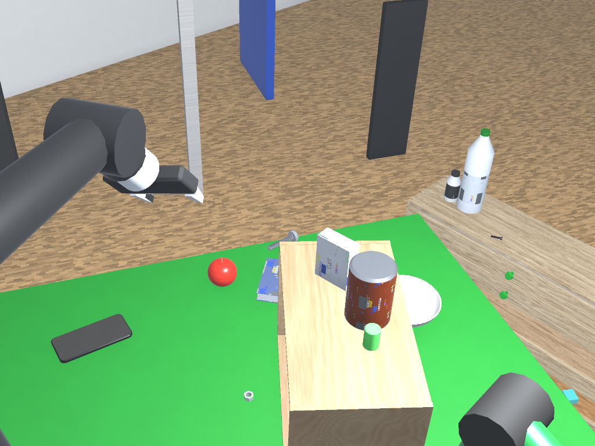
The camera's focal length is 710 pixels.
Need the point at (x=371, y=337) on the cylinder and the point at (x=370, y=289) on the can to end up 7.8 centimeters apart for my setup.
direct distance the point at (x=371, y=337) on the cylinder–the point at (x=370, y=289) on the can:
7.3 centimeters.
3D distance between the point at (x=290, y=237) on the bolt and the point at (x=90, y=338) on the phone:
51 centimeters.
